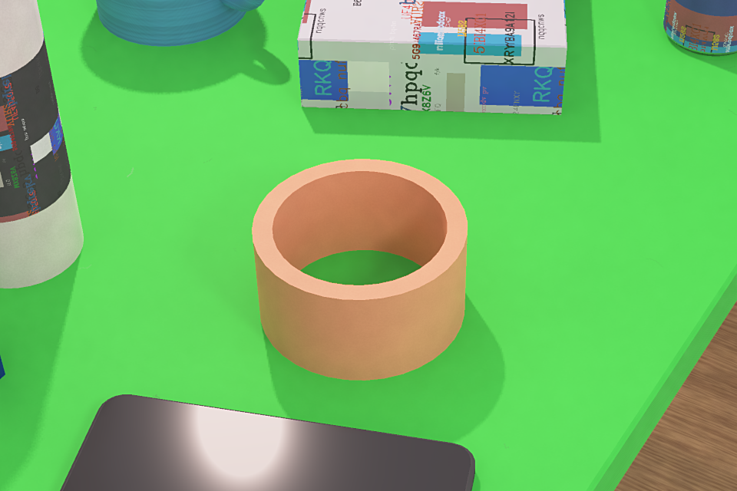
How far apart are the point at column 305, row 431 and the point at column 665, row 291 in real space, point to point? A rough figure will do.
Approximately 7 inches.

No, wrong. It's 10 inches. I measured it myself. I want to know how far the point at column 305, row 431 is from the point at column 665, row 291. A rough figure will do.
The answer is 10 inches.

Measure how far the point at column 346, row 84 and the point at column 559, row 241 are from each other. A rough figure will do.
8 inches

